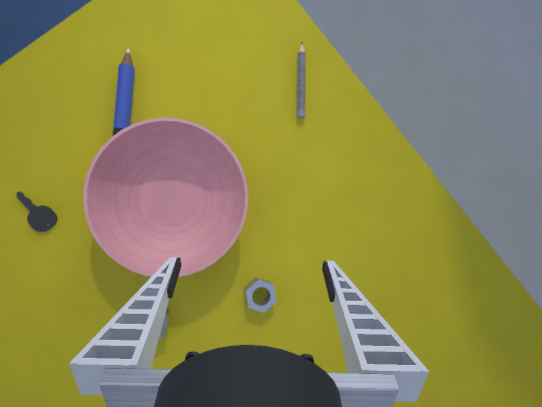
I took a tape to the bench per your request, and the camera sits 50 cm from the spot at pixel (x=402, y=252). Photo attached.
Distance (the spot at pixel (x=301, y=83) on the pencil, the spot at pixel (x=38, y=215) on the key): 36 cm.
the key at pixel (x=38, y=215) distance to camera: 39 cm.
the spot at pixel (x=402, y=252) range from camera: 50 cm.
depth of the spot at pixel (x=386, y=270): 49 cm.
